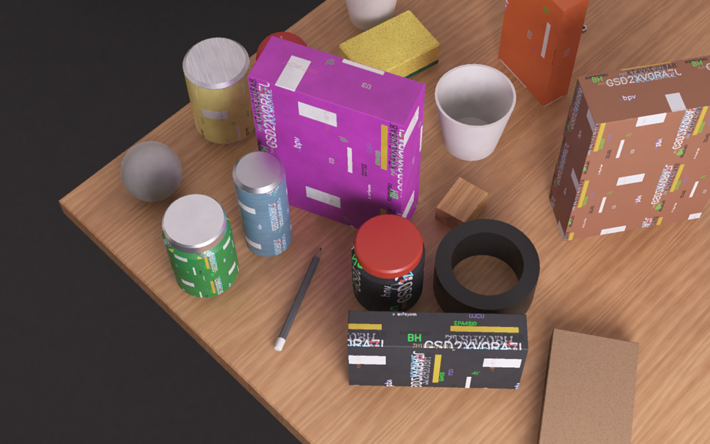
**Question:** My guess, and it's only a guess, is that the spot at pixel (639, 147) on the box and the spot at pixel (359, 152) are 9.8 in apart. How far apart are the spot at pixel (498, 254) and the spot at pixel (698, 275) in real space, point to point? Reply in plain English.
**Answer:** From the spot at pixel (498, 254) to the spot at pixel (698, 275) it is 8.6 in.

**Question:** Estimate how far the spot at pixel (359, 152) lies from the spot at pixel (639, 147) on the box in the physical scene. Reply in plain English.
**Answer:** As the crow flies, the spot at pixel (639, 147) on the box to the spot at pixel (359, 152) is 10.9 in.

